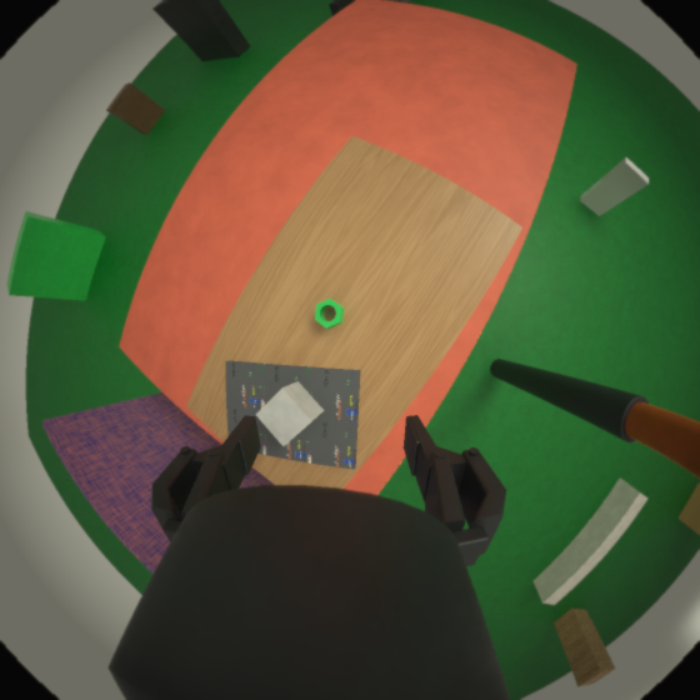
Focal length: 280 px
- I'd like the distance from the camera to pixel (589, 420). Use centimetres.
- Depth: 44 cm.
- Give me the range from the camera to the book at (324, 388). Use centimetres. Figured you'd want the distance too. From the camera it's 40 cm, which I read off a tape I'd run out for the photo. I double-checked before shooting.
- 40 cm from the camera.
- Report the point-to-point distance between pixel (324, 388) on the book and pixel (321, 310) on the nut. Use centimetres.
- It comes to 11 cm.
